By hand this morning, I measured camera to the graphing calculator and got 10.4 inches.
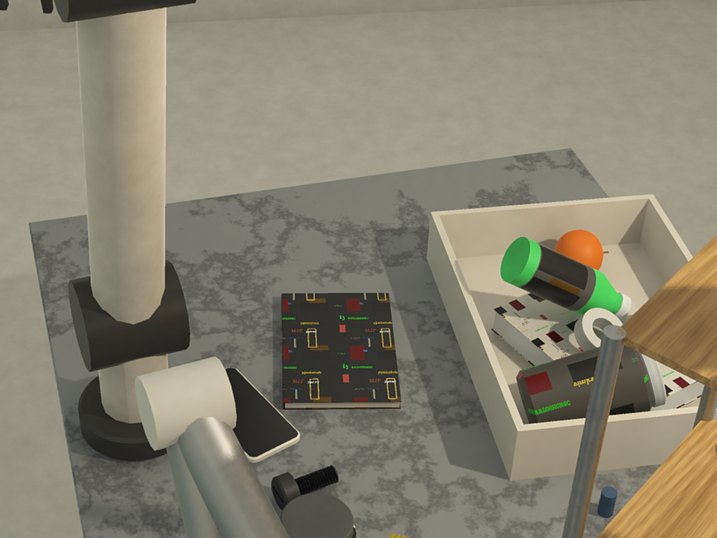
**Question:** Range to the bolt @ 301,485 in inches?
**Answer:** Roughly 54.8 inches from the viewpoint.

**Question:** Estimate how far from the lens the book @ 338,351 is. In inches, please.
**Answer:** About 62.3 inches from the camera.

